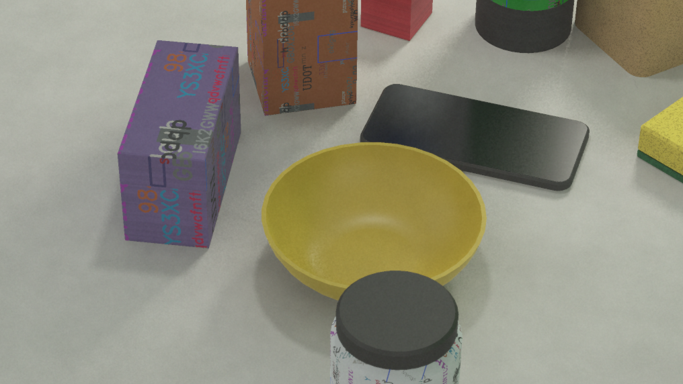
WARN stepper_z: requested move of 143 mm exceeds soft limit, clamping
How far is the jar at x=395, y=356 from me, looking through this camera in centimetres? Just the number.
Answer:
107.8
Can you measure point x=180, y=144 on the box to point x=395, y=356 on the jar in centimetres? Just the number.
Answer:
25.8
